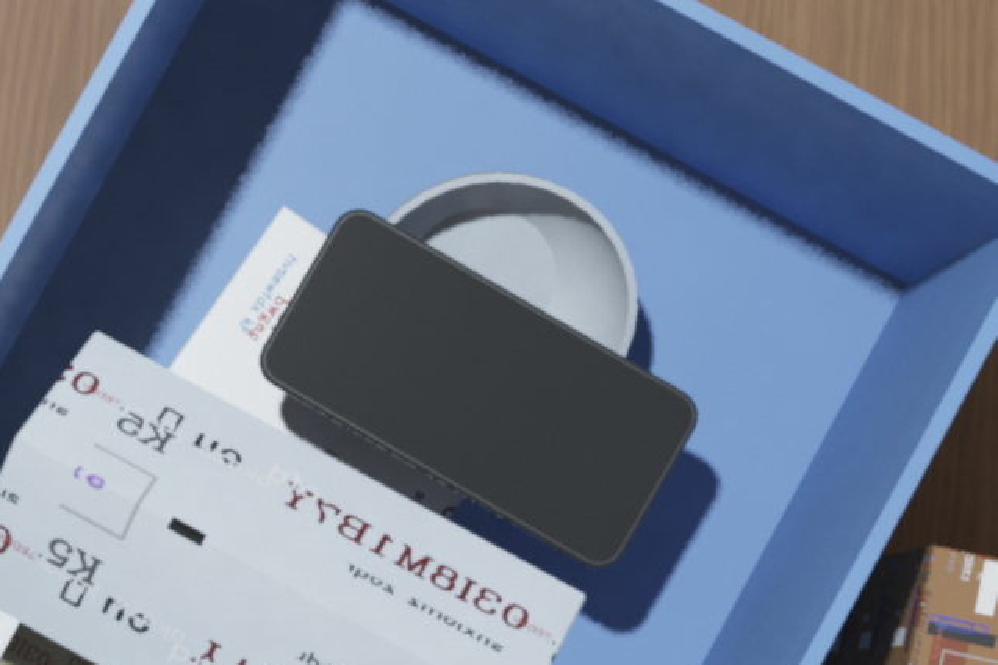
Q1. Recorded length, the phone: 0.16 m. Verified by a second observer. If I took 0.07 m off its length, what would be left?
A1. 0.09 m

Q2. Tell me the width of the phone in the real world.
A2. about 0.08 m

